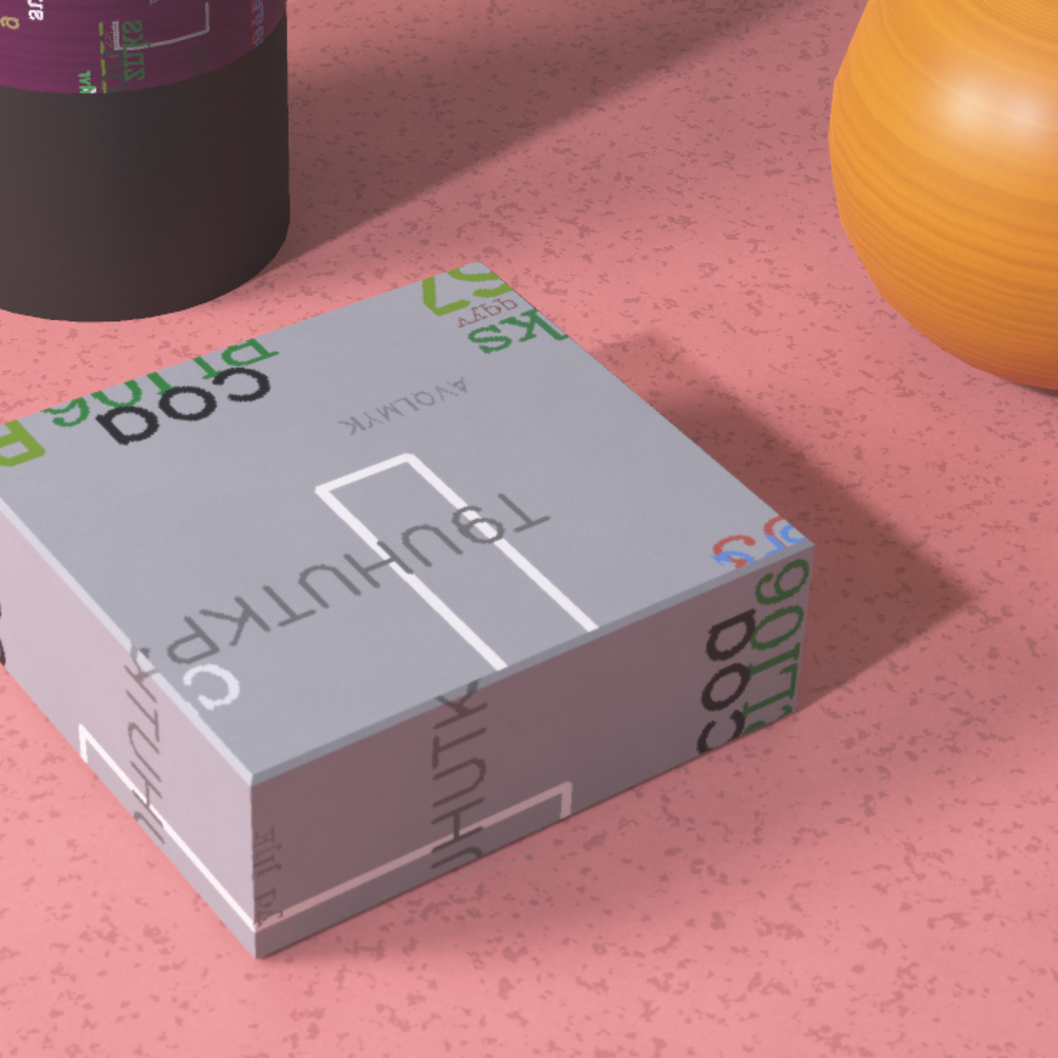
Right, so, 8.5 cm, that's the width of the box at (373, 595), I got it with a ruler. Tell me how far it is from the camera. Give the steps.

Real span = 8.5 cm (given)
Edge pixels: (53, 723), (682, 433)
Apparent span = √((682 − 53)² + (723 − 433)²) = 693 px
Focal length ≈ 3100 px
Depth = focal length × real span / apparent span = 3100 × 8.5 / 693 = 38.0 cm
